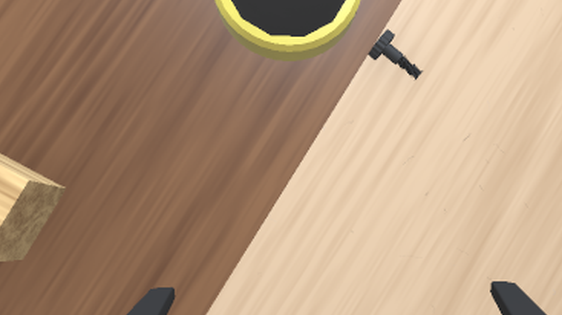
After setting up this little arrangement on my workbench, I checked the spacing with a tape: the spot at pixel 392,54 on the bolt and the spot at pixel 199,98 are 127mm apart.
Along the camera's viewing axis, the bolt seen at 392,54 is 340mm out.
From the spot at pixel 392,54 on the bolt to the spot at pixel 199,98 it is 127mm.
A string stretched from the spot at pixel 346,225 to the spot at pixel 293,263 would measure 42mm.
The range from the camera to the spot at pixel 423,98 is 351mm.
